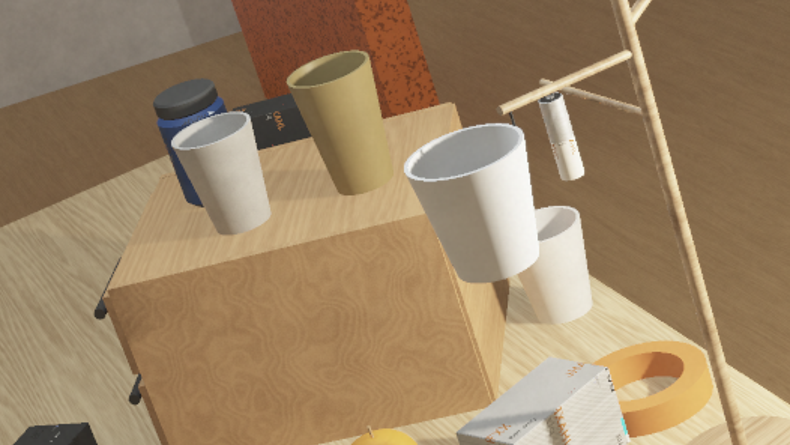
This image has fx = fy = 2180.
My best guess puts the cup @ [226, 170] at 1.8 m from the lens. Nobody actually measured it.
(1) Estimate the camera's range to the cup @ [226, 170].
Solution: ~1.85 m
